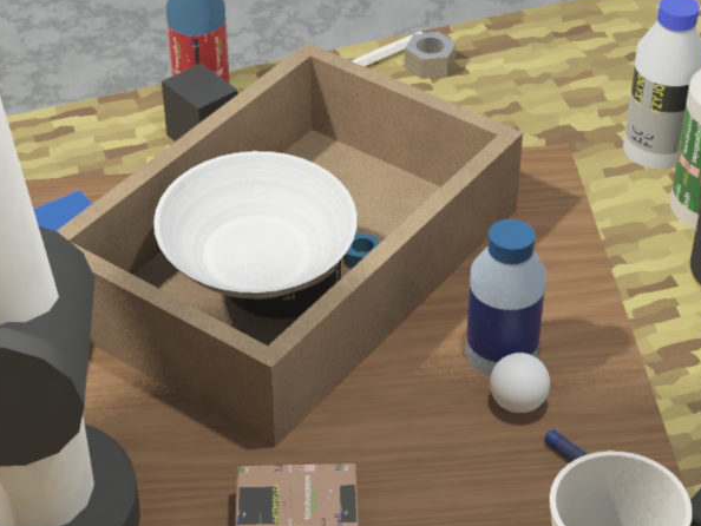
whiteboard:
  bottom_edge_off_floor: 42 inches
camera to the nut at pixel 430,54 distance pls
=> Its depth is about 53.5 inches.
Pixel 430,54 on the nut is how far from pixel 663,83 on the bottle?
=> They're about 8.7 inches apart.
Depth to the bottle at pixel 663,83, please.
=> Approximately 48.1 inches.
